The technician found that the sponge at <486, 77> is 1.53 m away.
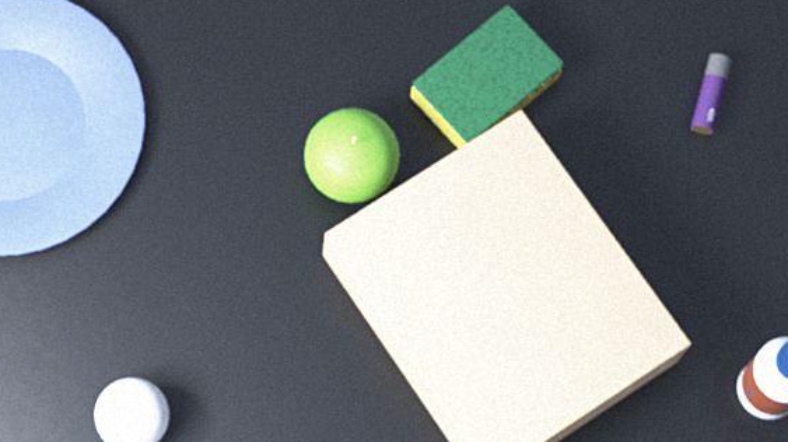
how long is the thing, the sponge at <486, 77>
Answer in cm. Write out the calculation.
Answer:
Distance from the camera = 153.0 cm (from the question)
Edge pixels: (434, 122), (538, 37)
Apparent size = √((538 − 434)² + (122 − 37)²) = 134 px
Focal length ≈ 2380 px
Actual size = distance from the camera × apparent size / focal length = 153.0 × 134 / 2380 = 8.6 cm
